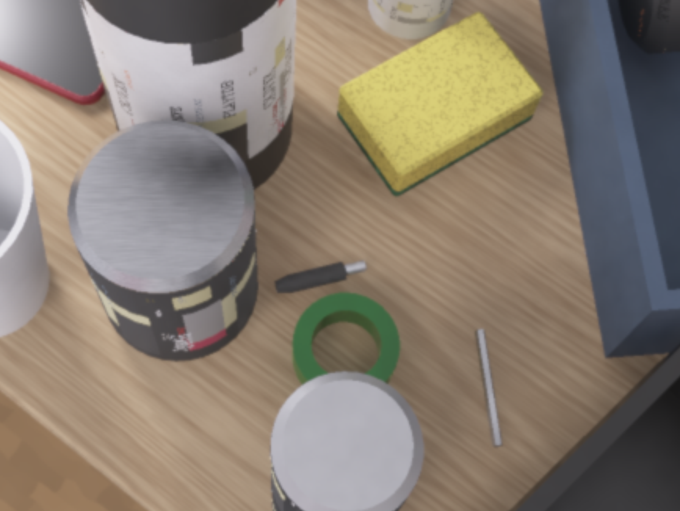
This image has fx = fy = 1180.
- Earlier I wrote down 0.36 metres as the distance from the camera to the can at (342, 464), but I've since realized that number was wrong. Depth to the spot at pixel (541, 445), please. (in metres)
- The depth is 0.547 metres.
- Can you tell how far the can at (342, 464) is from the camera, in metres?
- The camera is 0.405 metres from the can at (342, 464).
